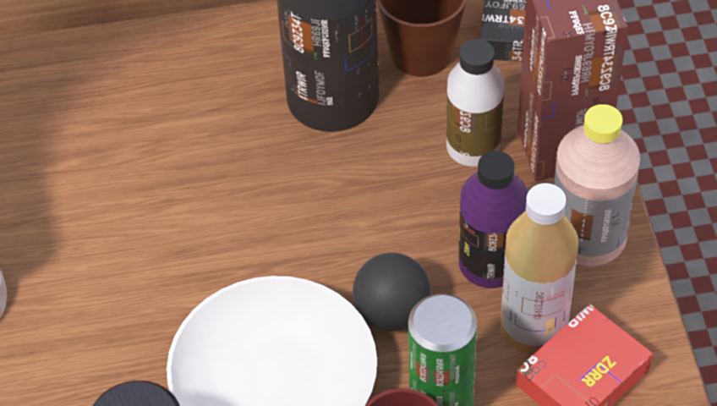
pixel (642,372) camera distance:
146 cm.
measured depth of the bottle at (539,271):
138 cm.
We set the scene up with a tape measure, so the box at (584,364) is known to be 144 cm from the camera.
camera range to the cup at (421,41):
161 cm.
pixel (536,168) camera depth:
157 cm.
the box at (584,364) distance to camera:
144 cm.
